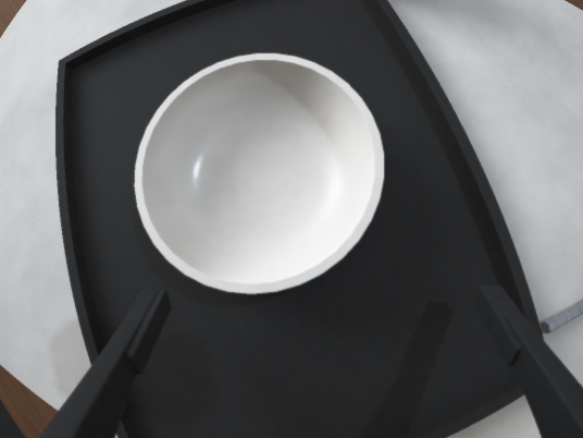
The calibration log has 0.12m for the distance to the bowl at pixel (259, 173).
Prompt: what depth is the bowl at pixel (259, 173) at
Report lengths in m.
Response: 0.12

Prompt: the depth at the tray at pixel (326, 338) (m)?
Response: 0.111

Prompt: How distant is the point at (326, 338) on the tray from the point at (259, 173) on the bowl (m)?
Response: 0.061

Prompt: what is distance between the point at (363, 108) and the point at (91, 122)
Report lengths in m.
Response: 0.119

